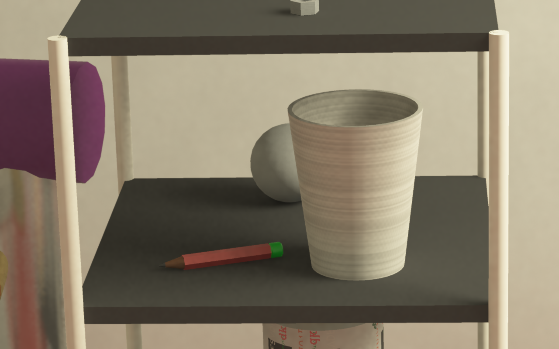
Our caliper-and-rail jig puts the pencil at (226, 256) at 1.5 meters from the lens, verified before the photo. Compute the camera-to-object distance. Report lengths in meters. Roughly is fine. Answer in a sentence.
It's 1.5 meters away.

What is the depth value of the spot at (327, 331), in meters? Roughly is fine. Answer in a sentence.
The camera is 1.5 meters from the spot at (327, 331).

